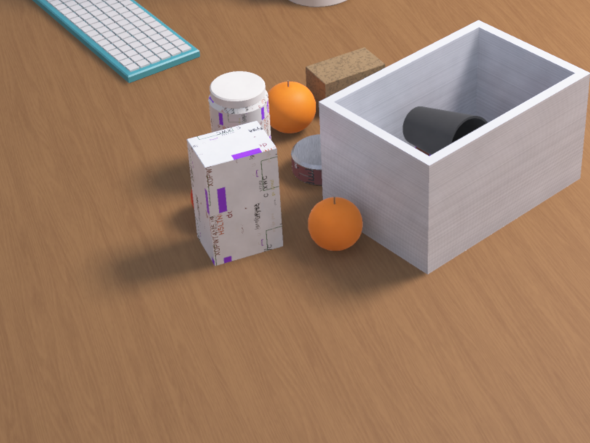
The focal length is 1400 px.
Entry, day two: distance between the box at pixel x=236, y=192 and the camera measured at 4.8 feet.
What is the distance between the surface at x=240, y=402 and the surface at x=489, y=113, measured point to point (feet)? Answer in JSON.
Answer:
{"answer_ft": 1.7}
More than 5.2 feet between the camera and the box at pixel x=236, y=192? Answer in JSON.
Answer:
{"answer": false}
